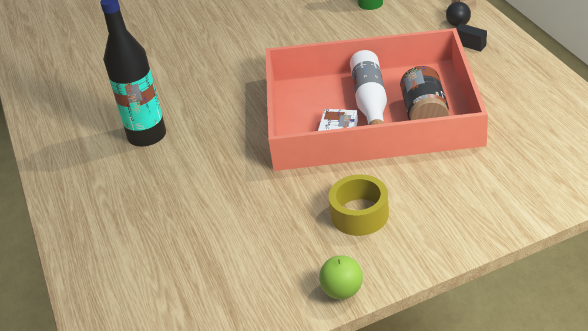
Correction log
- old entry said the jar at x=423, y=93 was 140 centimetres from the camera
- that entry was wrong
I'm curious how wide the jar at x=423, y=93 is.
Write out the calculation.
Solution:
Distance from the camera ≈ 159.5 cm
Edge pixels: (403, 98), (442, 88)
Apparent size = √((442 − 403)² + (98 − 88)²) = 40 px
Focal length ≈ 840 px
Real size = distance from the camera × apparent size ÷ focal length = 159.5 × 40 ÷ 840 = 7.6 cm
